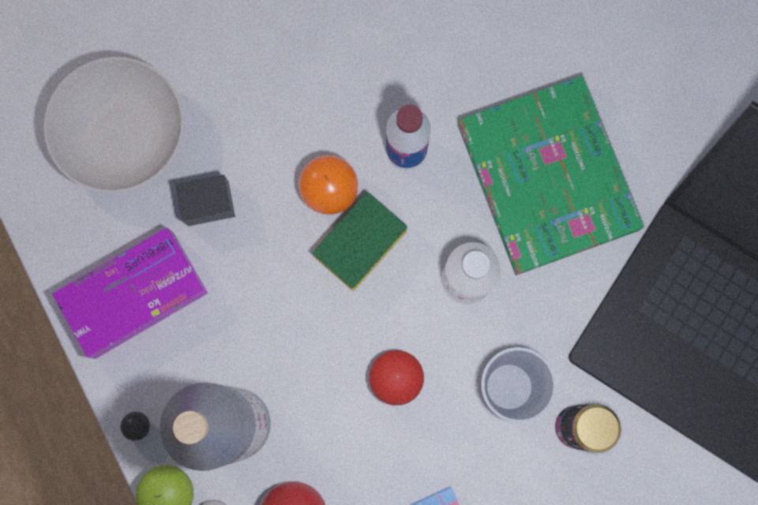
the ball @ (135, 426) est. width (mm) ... 34
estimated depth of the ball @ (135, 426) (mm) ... 1271
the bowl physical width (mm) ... 169
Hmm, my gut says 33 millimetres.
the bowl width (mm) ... 169
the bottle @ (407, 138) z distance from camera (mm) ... 1226
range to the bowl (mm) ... 1358
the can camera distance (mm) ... 1172
